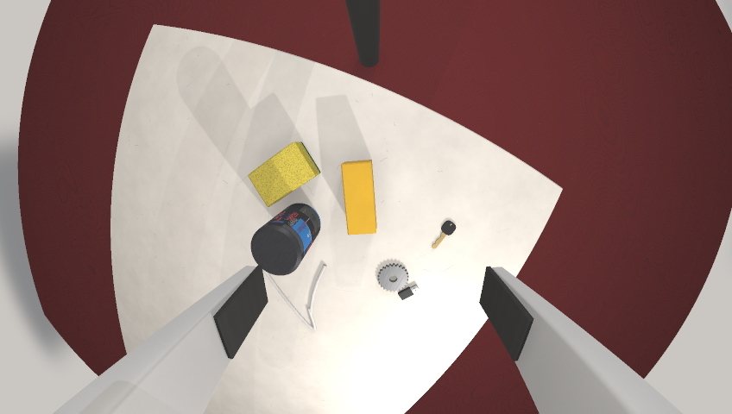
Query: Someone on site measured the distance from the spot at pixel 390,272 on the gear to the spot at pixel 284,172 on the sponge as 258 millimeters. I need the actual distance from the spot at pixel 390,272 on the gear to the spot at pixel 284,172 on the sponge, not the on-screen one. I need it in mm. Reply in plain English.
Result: 258 millimeters
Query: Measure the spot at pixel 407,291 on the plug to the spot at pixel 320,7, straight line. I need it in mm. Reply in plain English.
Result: It comes to 1419 millimeters.
